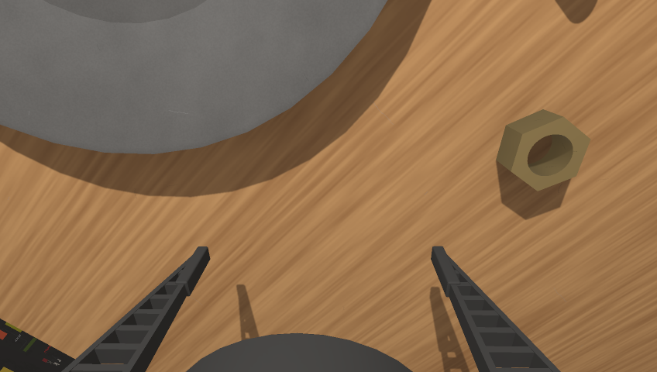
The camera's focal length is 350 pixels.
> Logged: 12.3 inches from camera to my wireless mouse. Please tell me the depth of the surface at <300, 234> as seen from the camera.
about 8 inches
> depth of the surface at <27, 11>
about 5.9 inches
